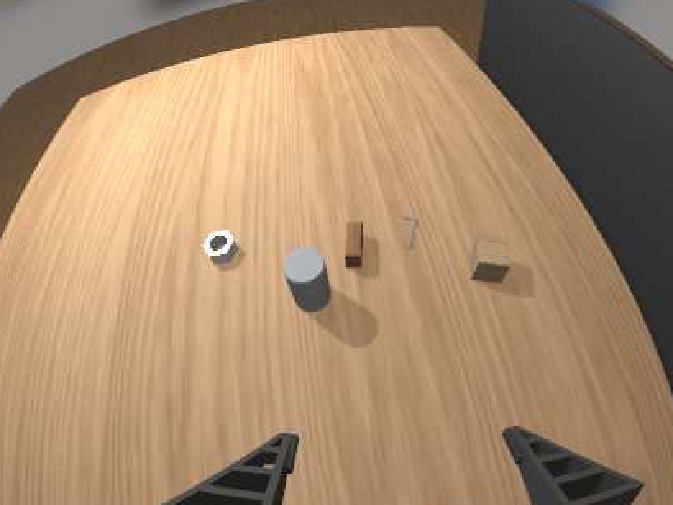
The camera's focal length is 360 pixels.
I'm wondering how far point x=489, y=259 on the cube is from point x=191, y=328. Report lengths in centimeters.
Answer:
35.9 cm
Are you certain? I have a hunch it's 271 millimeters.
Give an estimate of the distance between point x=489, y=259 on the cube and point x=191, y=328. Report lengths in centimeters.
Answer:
35.9 cm
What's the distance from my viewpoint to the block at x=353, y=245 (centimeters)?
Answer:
42.3 cm
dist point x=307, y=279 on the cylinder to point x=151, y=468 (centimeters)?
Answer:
27.6 cm
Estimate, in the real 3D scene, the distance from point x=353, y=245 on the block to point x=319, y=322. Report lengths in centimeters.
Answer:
9.8 cm
